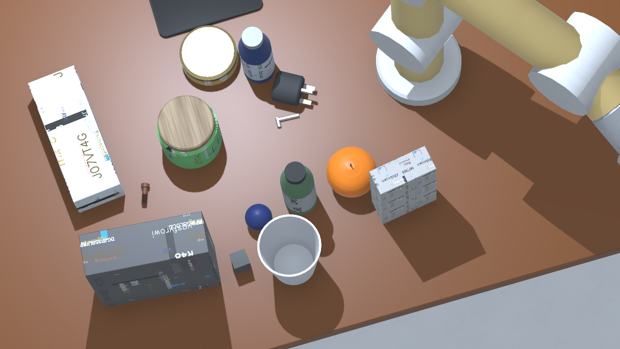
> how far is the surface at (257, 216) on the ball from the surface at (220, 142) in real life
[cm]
13
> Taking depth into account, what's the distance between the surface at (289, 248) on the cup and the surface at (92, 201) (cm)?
29
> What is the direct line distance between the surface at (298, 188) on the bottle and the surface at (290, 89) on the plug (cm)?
19
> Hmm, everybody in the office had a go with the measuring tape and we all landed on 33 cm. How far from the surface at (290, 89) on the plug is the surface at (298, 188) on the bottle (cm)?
33
